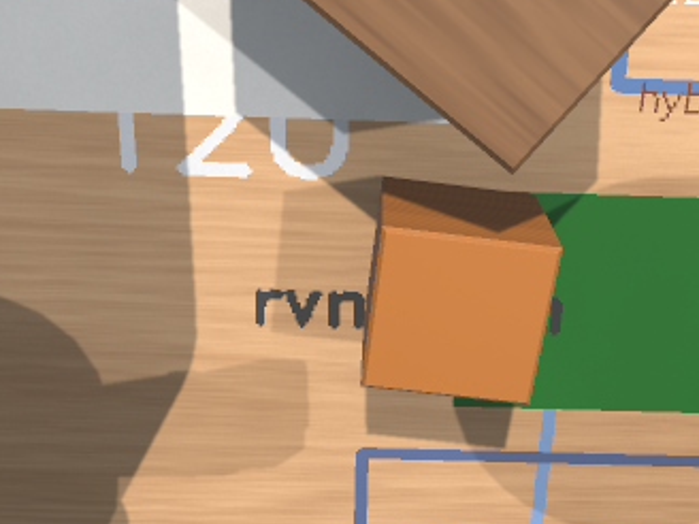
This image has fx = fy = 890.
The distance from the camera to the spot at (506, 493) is 18.9 centimetres.
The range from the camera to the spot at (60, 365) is 18.1 centimetres.
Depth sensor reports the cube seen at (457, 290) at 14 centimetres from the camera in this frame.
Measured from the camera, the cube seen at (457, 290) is 14 centimetres away.
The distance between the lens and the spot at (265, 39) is 15.5 centimetres.
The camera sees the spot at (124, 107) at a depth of 16 centimetres.
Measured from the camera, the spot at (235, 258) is 17 centimetres away.
